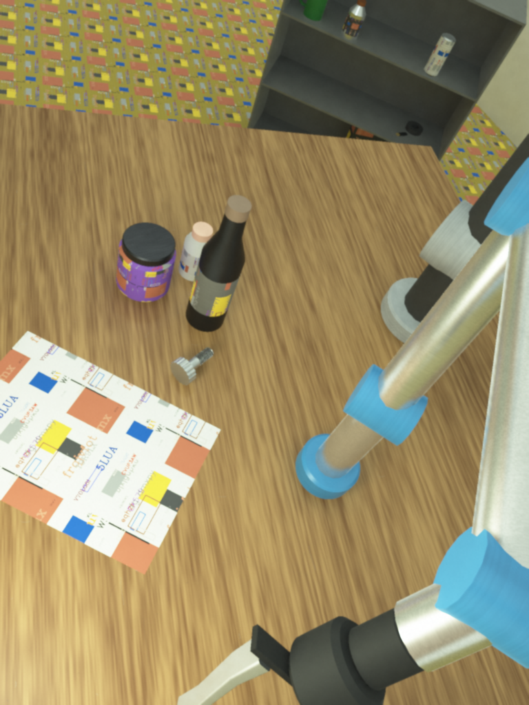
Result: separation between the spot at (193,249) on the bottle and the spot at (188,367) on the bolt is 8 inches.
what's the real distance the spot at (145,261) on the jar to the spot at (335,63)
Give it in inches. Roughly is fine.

82

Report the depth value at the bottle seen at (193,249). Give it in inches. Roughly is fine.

36

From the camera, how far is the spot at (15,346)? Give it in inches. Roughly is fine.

32

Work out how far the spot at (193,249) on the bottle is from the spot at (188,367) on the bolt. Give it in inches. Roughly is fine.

8

